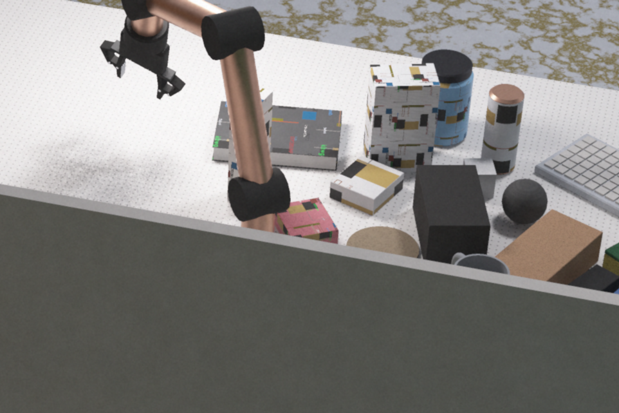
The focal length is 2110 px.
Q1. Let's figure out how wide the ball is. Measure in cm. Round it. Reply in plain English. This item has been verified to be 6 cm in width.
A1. Using the given value, 6 cm.

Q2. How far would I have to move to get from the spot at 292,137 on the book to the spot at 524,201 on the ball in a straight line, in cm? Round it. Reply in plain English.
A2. 35 cm

